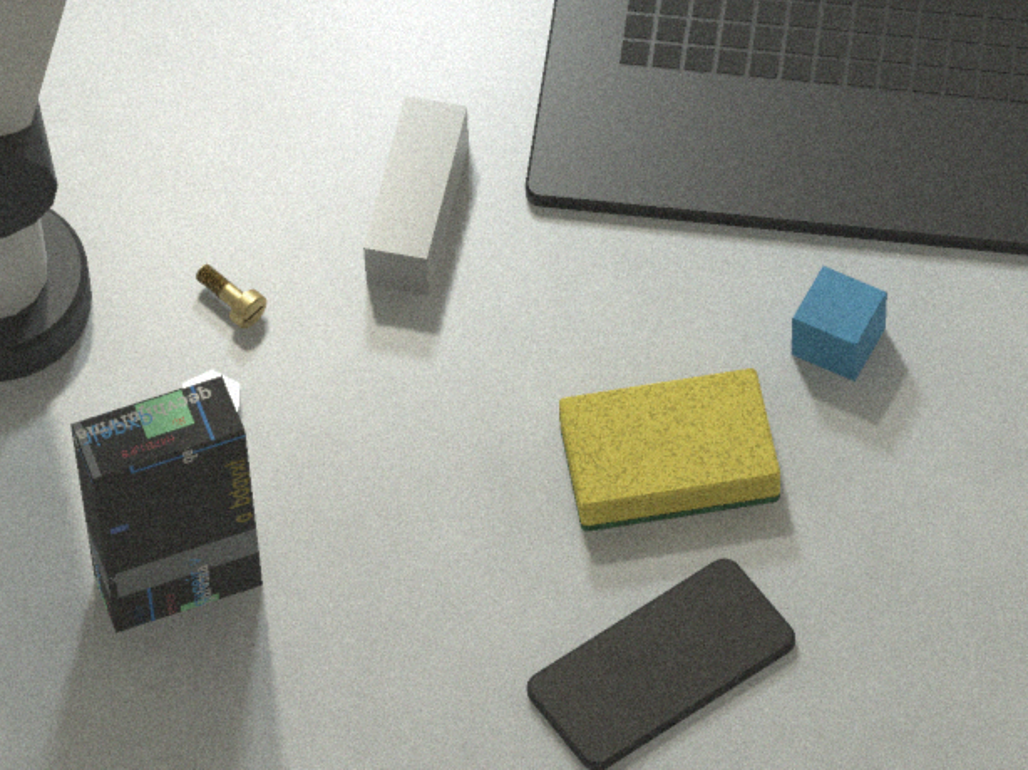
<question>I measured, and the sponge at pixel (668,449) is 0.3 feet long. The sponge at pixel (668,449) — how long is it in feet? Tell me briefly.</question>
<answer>0.3 feet, going by the figure you gave.</answer>
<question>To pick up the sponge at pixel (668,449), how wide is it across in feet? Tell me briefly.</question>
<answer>0.2 feet wide.</answer>
